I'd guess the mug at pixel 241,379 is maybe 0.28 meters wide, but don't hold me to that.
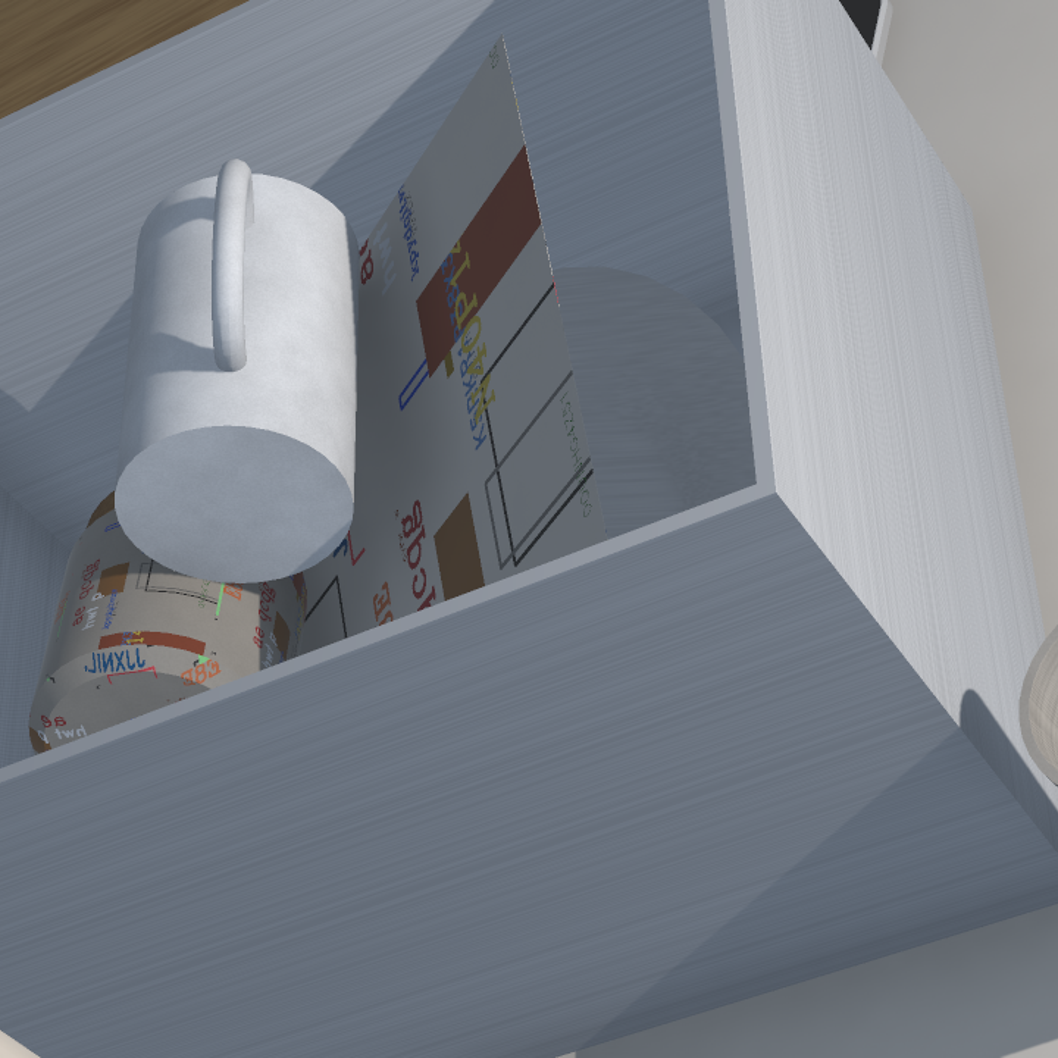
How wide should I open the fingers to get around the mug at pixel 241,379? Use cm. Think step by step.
Distance ≈ 100.5 cm
Edges: (126, 361), (356, 382)
Span in the image = sqrt((356 - 126)^2 + (382 - 361)^2) = 231 px
Focal length ≈ 3110 px
True span = distance * span in the image / focal length = 100.5 * 231 / 3110 = 7.5 cm
